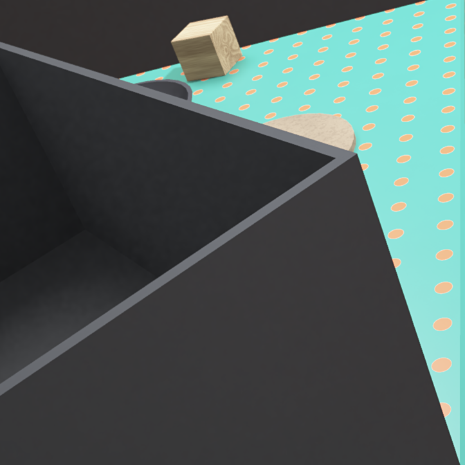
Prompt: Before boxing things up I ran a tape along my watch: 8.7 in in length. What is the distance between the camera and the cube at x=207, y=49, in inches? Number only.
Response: 26.2

